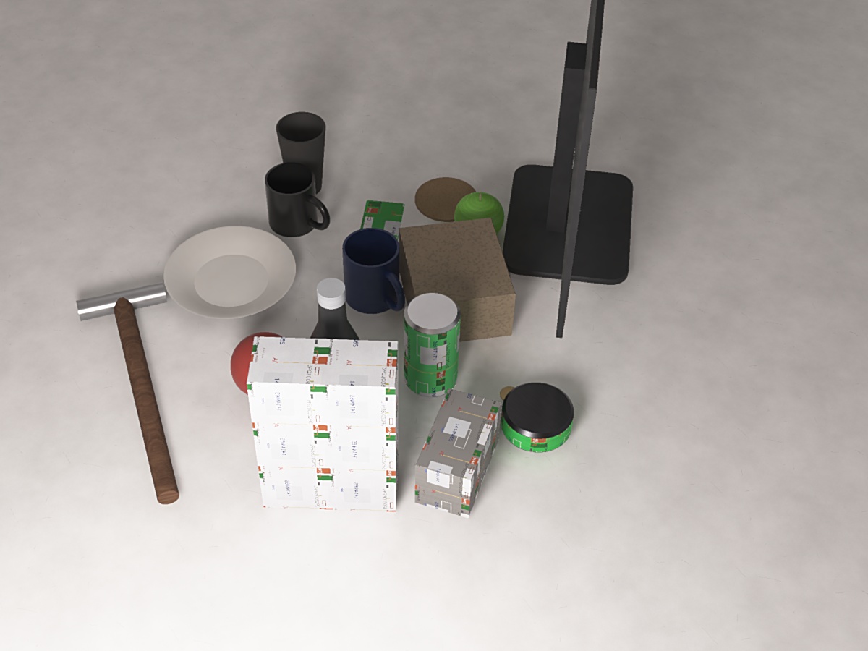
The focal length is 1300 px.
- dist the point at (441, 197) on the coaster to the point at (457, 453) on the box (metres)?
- 0.5 m
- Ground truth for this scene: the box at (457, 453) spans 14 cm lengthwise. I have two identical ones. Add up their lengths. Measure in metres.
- 0.28 m
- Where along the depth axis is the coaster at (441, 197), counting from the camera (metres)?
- 1.88 m
